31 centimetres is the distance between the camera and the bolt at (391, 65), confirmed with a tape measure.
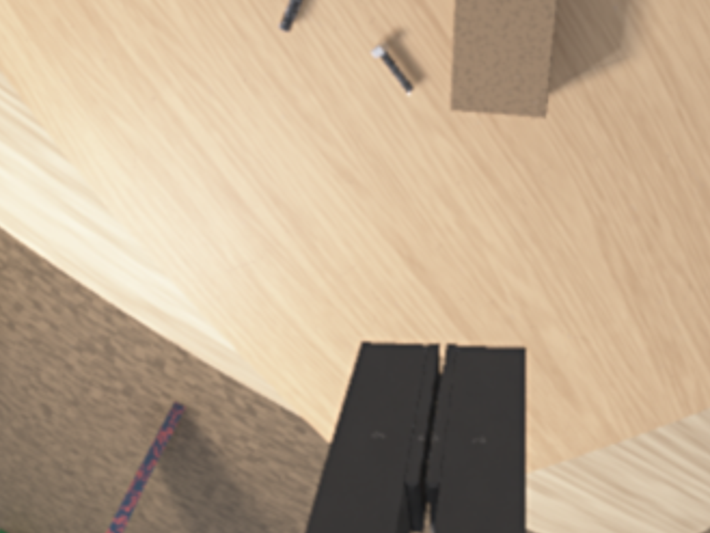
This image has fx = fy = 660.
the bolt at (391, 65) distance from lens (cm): 31
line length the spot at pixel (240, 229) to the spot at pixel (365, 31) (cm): 14.6
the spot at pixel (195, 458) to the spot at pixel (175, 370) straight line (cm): 31.7
